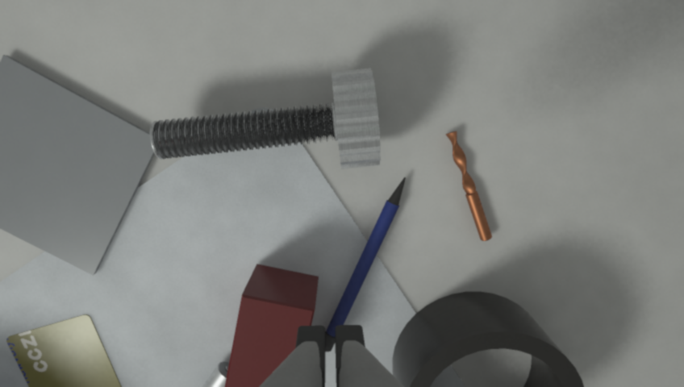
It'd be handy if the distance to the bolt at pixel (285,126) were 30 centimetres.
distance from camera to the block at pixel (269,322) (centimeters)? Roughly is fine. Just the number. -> 23
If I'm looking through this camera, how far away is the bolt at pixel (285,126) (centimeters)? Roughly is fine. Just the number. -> 23
